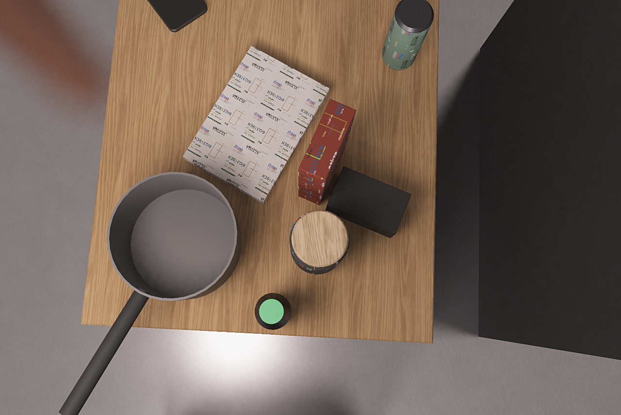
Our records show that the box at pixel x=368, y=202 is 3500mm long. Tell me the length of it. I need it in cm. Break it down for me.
3500mm can't be right, so I'll go by the picture.
Depth: about 82.5 cm
Edges: (333, 188), (402, 216)
Apparent size = sqrt((402 - 333)^2 + (216 - 188)^2) = 74 px
Focal length: about 590 px
Real size = depth * apparent size / focal length = 82.5 * 74 / 590 = 10.3 cm
